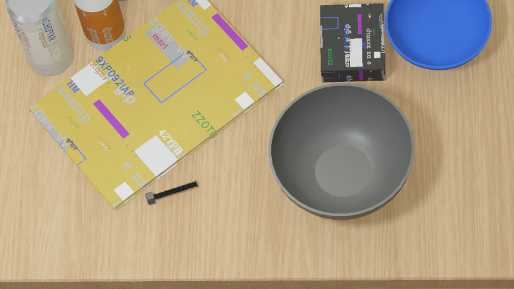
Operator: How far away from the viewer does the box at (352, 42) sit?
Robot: About 2.08m.
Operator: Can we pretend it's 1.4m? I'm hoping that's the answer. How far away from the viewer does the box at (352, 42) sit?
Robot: About 2.08m.
